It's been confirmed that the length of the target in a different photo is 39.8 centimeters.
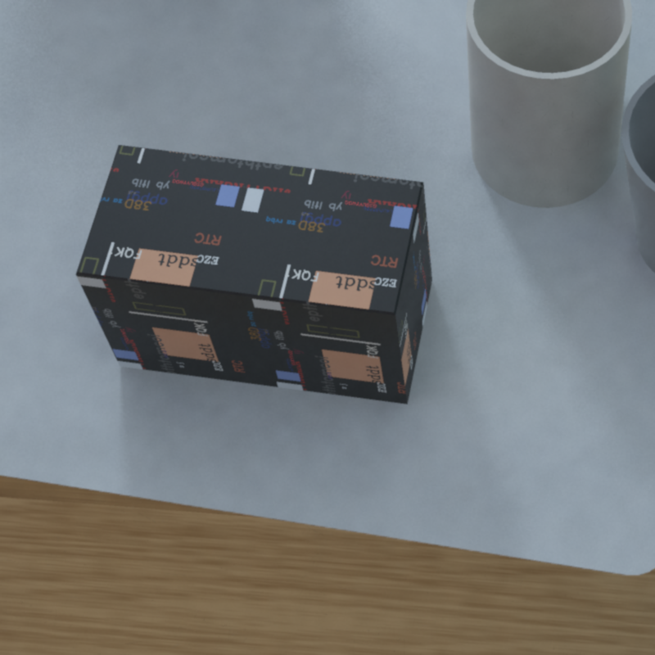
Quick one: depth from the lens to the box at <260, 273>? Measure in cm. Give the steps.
Physical size ≈ 14.7 cm
Edges: (84, 249), (428, 295)
Size in the image = √((428 - 84)² + (295 - 249)²) = 347 px
Focal length ≈ 1540 px
Depth = focal length × physical size / size in the image = 1540 × 14.7 / 347 = 65.2 cm
